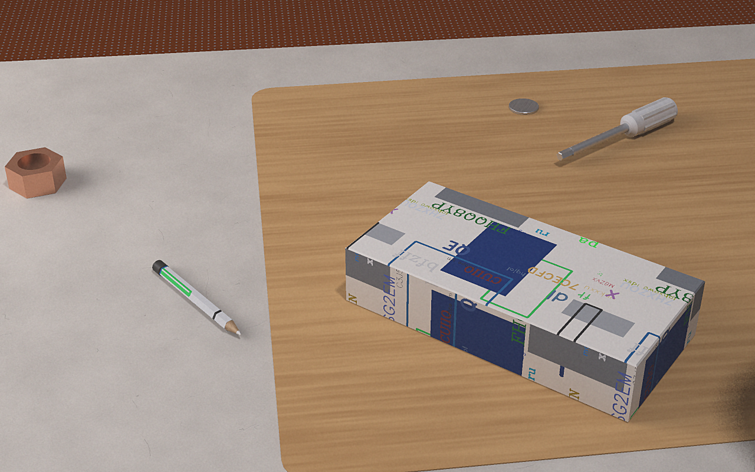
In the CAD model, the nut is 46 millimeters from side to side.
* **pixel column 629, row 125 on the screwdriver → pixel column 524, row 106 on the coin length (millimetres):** 103
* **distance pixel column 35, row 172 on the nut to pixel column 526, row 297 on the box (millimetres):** 424
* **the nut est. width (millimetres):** 46
